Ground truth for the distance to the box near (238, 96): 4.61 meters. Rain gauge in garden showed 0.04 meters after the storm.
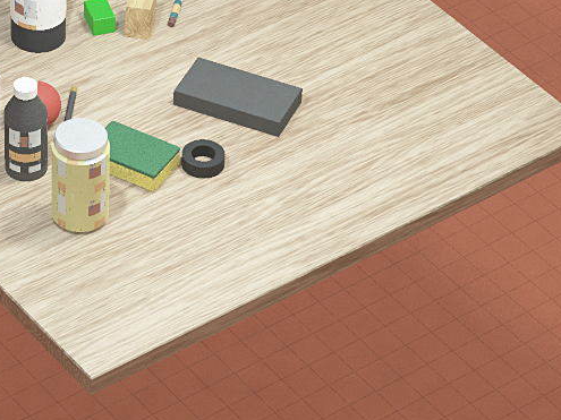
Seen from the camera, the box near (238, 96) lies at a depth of 4.61 meters.
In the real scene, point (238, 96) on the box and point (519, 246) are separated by 1.44 meters, point to point.
